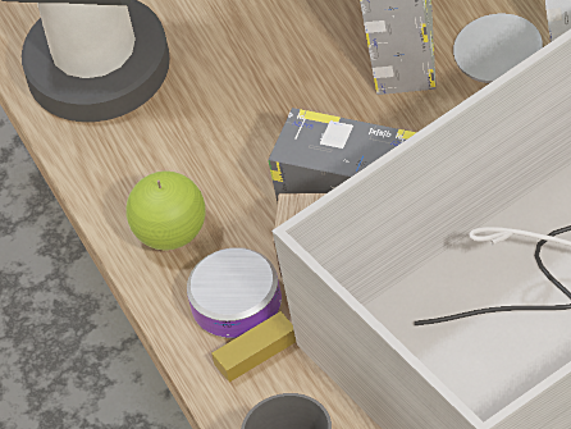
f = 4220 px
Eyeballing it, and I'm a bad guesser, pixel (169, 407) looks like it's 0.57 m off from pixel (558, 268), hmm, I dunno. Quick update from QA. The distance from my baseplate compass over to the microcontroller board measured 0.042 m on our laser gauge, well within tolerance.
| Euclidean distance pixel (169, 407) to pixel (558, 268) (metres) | 1.19 |
